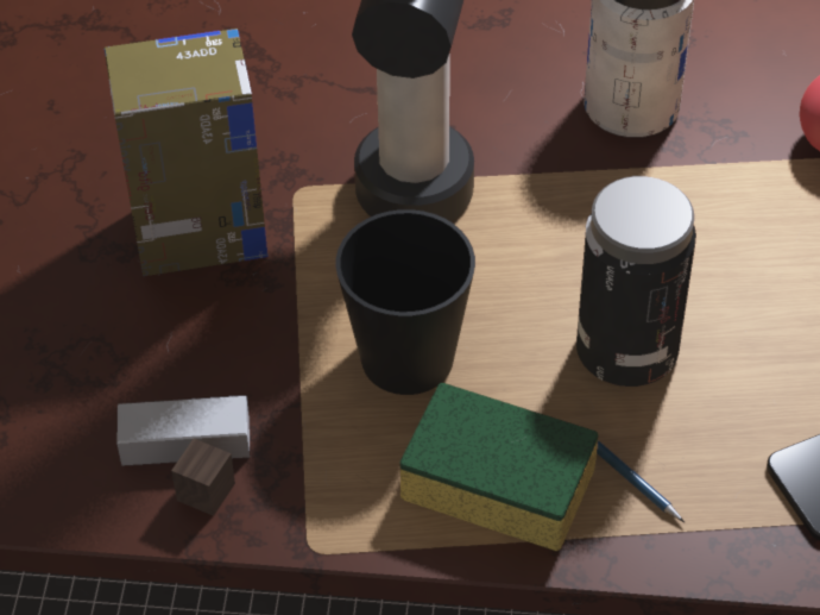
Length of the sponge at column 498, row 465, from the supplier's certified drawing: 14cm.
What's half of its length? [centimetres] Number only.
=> 7
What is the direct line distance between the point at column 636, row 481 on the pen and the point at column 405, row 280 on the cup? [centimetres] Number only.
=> 26
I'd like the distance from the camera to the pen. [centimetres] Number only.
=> 161
